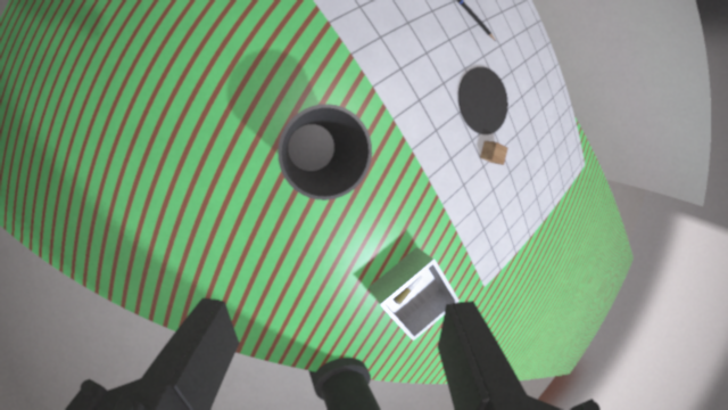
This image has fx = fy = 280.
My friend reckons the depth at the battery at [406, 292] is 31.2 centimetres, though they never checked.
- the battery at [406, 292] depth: 36.3 centimetres
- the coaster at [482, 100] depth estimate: 34.8 centimetres
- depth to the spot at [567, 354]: 78 centimetres
